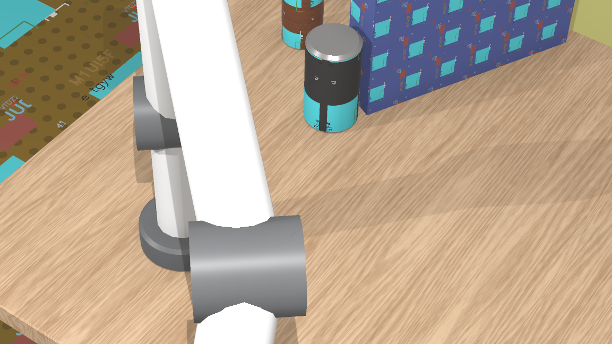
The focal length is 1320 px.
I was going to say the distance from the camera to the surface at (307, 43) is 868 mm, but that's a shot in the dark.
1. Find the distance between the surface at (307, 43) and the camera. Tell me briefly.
It's roughly 1513 mm from the lens.
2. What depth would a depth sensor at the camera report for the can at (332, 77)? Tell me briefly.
Looks like 1513 mm.
